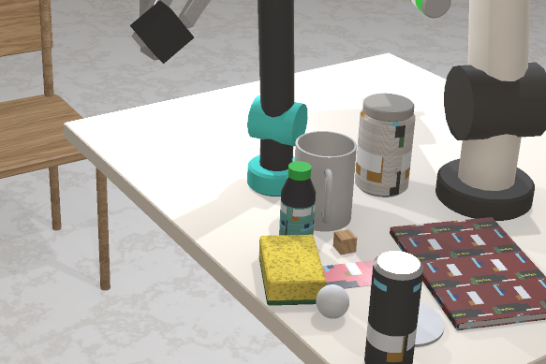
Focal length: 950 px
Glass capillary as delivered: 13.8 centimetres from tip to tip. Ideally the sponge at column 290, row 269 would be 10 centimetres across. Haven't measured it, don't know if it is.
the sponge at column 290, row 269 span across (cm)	7.5
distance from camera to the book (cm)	120.9
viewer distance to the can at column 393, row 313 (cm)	99.6
